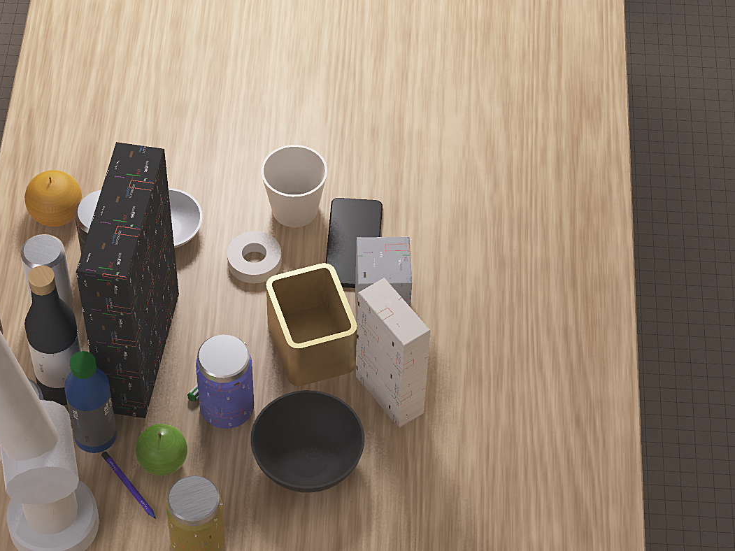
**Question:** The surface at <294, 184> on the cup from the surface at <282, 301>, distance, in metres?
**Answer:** 0.2 meters

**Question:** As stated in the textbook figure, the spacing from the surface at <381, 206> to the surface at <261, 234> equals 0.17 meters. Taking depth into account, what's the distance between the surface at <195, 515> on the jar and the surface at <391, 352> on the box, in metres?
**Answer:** 0.31 meters

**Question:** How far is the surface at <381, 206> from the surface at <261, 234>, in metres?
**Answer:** 0.17 meters

